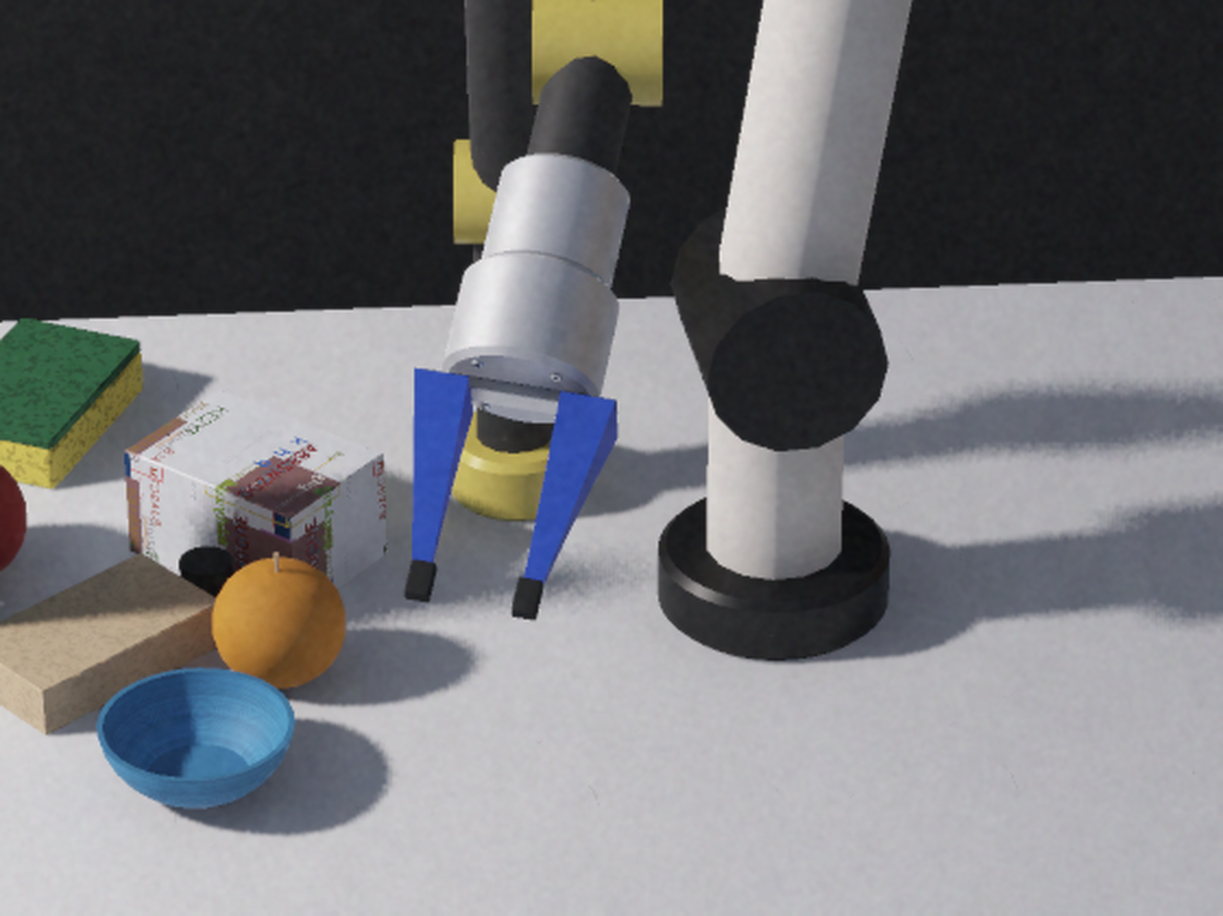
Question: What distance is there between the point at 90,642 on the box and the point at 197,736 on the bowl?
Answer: Approx. 0.08 metres

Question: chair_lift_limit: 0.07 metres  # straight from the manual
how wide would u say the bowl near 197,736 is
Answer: Approx. 0.09 metres

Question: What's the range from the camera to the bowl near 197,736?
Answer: Approx. 2.43 metres

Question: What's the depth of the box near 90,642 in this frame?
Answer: Approx. 2.47 metres

